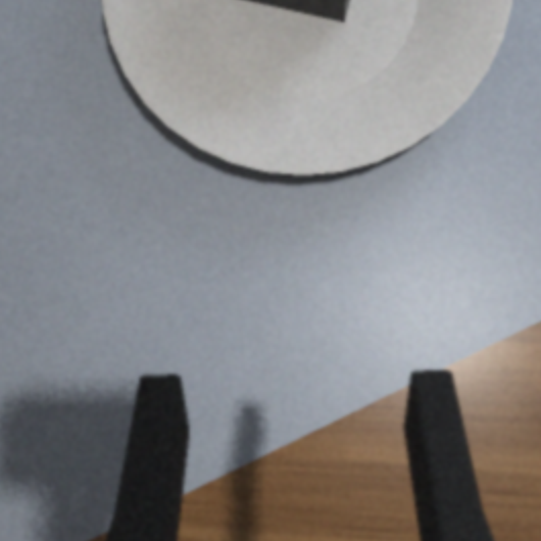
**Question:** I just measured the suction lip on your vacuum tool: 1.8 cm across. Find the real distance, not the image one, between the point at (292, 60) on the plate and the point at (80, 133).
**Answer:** 11.1 cm.

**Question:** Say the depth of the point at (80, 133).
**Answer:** 37.7 cm.

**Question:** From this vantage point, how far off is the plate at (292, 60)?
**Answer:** 36.9 cm.

